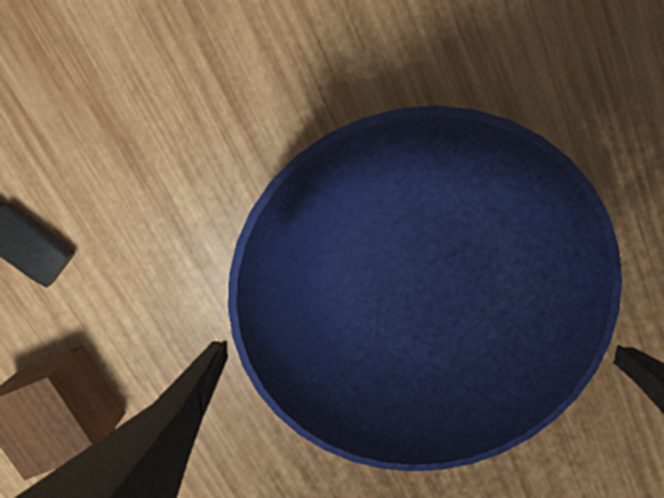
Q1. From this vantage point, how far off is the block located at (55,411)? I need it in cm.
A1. 18.4 cm.

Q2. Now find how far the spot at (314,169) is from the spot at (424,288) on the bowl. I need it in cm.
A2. 6.8 cm.

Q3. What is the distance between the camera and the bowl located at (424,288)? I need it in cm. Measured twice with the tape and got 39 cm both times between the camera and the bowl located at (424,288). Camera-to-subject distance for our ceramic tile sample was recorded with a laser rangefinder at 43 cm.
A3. 39 cm.

